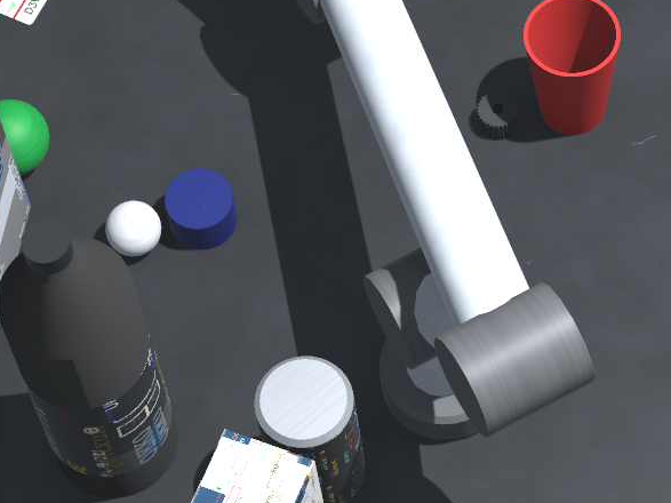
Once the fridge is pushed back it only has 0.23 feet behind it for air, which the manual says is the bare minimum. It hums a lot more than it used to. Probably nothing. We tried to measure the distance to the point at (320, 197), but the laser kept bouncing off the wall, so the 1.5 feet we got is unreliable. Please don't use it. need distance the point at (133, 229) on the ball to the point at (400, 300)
Approx. 0.9 feet

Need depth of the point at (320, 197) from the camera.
Approx. 7.2 feet

